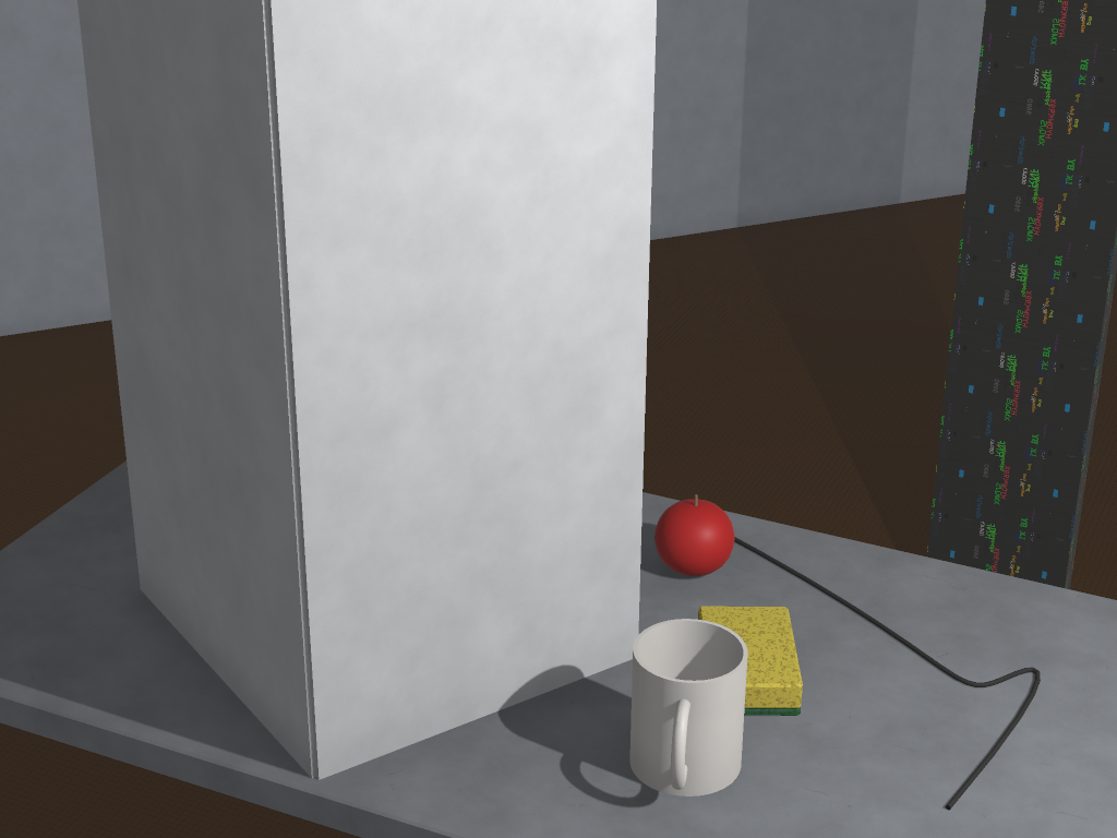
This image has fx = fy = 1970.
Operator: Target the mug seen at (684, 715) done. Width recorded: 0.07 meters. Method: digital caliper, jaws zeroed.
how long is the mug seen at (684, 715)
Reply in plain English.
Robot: 0.11 meters.
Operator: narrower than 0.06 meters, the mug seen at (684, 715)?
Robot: no
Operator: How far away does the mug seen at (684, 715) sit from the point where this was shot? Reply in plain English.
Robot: It's 1.2 meters away.
